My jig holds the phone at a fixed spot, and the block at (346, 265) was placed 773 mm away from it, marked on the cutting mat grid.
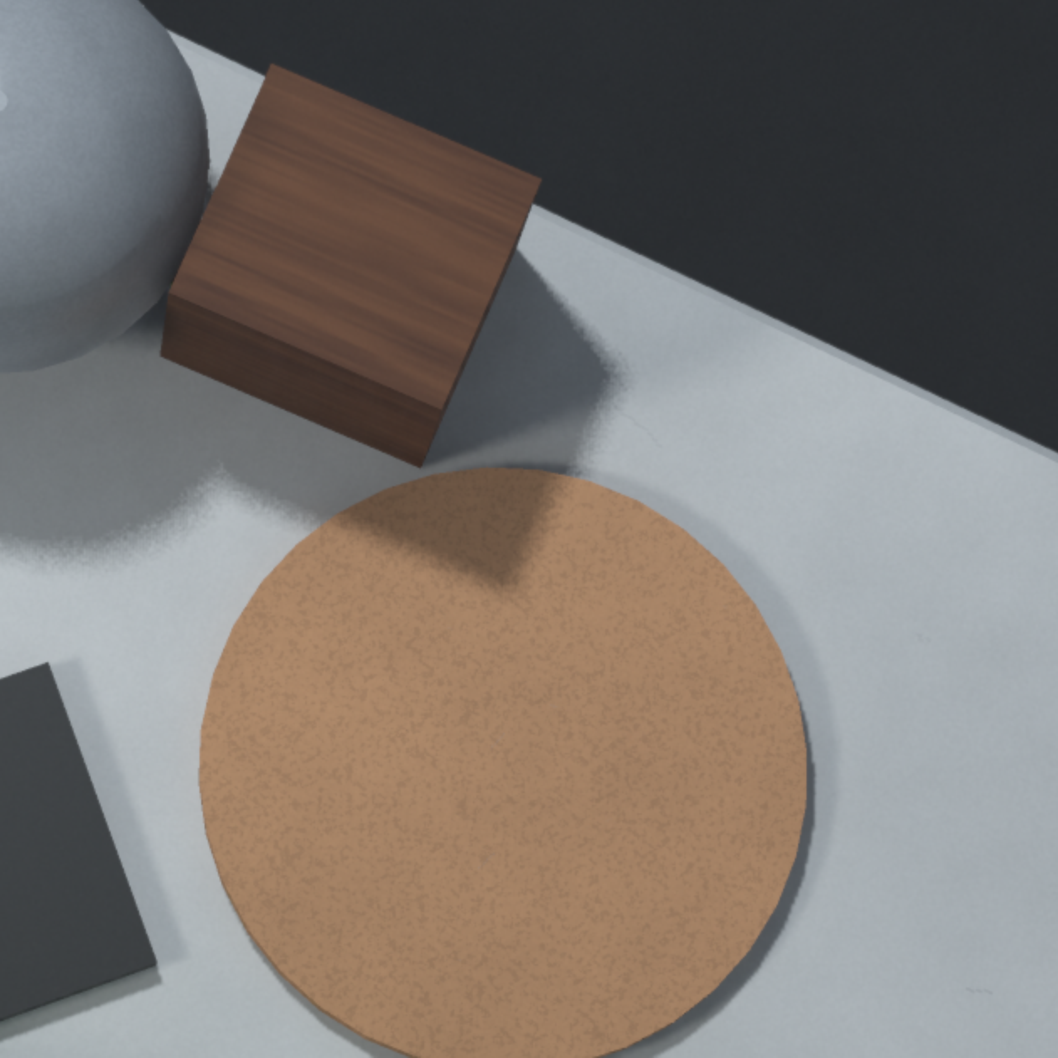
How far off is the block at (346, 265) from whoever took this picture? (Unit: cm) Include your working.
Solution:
Distance from the camera ≈ 77.3 cm (your figure)
So the depth is 77.3 cm.
